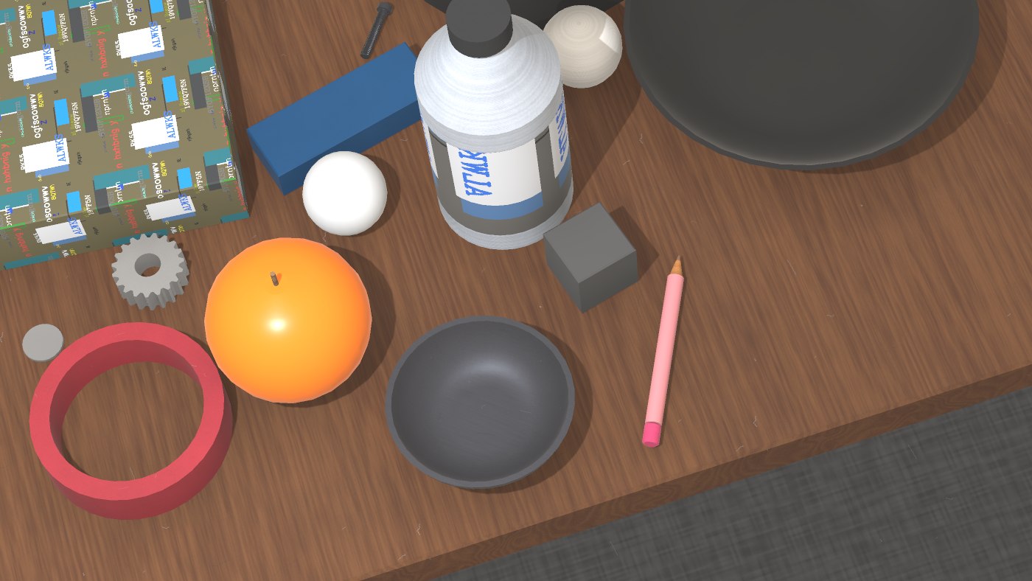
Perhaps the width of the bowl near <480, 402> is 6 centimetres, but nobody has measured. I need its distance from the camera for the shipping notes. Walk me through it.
True span: about 9.1 cm
Opposite edges: (385, 402), (574, 402)
Span in pixels = 574 - 385 = 189 px
Focal length: about 2510 px
Distance from the camera = focal length * true span / span in pixels = 2510 * 9.1 / 189 = 120.9 cm
